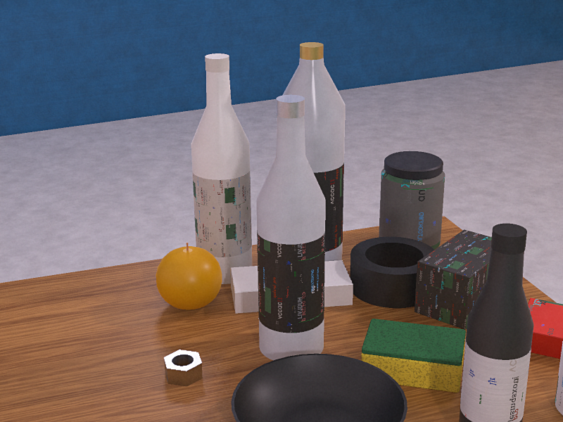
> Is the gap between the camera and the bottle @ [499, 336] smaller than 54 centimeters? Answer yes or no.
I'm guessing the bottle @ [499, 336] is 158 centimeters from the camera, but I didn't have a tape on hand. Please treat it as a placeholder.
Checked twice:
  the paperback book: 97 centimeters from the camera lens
No
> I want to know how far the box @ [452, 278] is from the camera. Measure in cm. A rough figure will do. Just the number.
107
